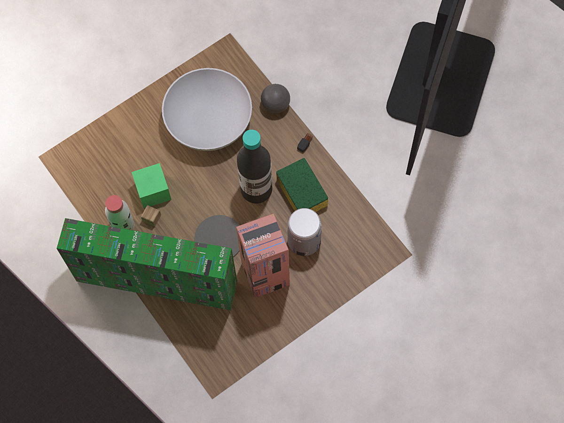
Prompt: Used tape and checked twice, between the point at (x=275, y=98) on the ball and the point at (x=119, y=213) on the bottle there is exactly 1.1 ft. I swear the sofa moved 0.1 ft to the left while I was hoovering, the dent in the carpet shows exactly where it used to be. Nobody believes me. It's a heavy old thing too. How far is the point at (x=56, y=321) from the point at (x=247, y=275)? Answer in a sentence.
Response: It comes to 3.3 ft.

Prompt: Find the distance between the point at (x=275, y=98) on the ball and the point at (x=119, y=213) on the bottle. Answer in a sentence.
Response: It's 1.1 ft.

